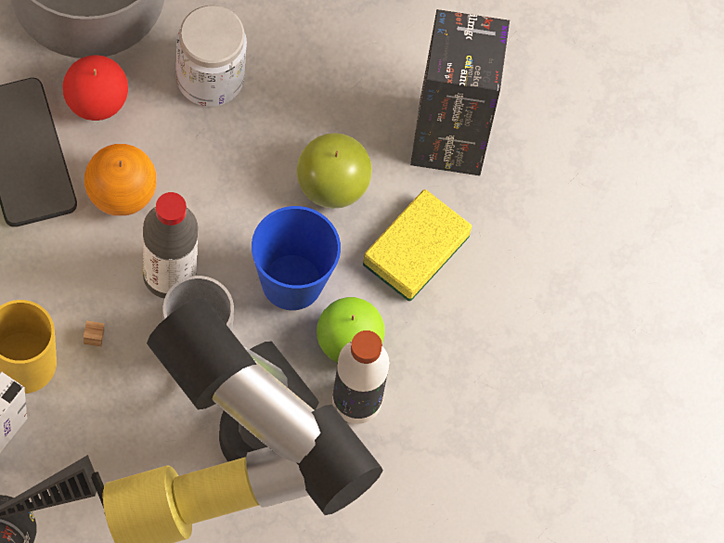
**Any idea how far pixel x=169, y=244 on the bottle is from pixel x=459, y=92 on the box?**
0.32 meters.

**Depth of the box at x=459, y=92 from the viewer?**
3.22 meters.

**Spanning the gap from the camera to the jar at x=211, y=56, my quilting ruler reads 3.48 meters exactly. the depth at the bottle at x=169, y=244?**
3.37 meters.

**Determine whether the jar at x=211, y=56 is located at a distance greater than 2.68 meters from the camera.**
Yes.

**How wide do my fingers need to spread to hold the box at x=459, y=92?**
0.08 meters.

